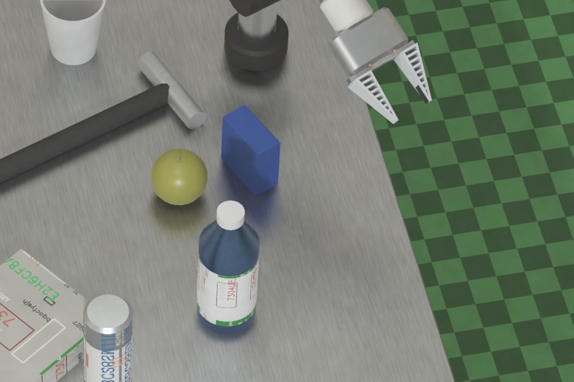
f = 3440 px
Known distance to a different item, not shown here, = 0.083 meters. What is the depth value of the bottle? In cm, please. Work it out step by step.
True size ≈ 6.5 cm
Edges: (198, 266), (258, 268)
Size in the image = √((258 - 198)² + (268 - 266)²) = 60 px
Depth = focal length · true size / size in the image = 3440 · 6.5 / 60 = 372.7 cm
